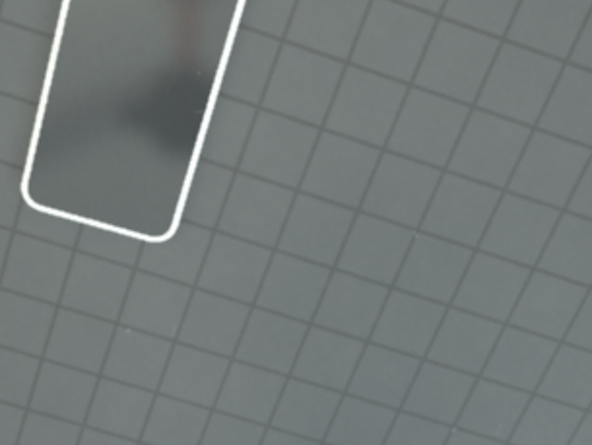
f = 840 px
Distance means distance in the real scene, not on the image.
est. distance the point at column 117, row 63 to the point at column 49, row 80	3 centimeters
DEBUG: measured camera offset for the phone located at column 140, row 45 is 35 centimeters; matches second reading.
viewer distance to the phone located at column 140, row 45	35 centimeters
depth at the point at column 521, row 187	40 centimeters
